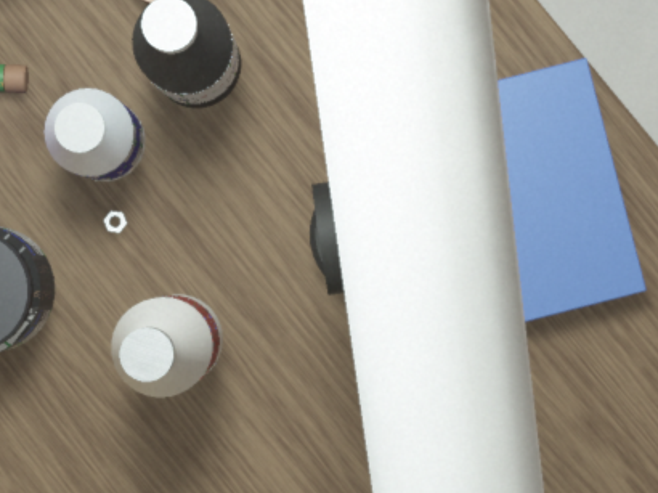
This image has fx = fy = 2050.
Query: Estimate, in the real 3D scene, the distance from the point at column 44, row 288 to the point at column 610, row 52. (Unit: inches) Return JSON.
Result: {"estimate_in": 45.4}
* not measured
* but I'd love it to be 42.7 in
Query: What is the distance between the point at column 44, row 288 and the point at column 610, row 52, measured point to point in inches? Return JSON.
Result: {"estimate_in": 45.4}
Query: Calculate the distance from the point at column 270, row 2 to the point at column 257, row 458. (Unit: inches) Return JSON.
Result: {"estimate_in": 12.1}
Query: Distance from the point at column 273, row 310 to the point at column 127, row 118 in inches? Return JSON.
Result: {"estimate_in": 7.1}
